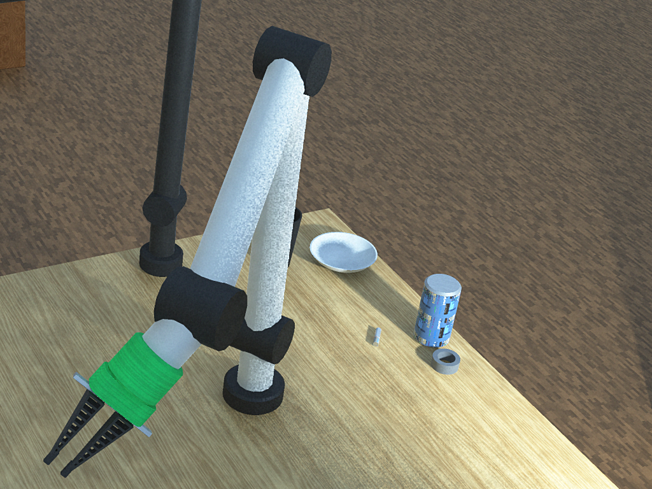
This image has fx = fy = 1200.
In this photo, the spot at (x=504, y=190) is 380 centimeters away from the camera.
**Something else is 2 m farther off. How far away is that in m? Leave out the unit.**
5.8

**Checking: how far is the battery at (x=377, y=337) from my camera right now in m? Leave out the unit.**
1.8

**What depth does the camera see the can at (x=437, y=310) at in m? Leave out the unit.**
1.76

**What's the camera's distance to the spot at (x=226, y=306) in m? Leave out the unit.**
1.15

